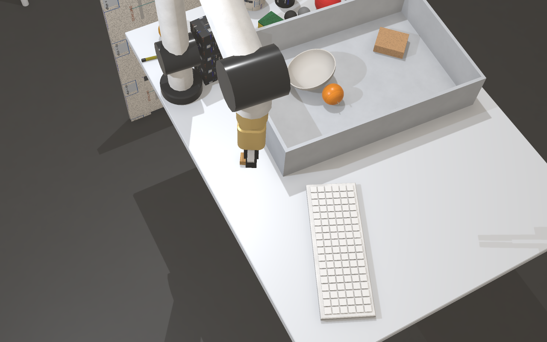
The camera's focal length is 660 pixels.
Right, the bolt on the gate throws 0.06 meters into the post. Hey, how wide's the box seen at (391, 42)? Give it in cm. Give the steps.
Depth ≈ 194.6 cm
Edge pixels: (376, 38), (405, 46)
Span in the image = √((405 - 376)² + (46 - 38)²) = 30 px
Actual span = depth × span in the image / focal length = 194.6 × 30 / 660 = 8.8 cm
